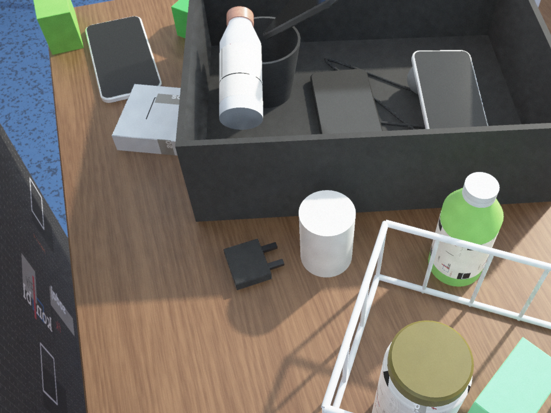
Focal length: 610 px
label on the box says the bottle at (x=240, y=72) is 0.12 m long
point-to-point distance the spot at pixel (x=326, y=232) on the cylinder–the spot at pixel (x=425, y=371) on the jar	0.16 m
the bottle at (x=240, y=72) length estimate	0.12 m
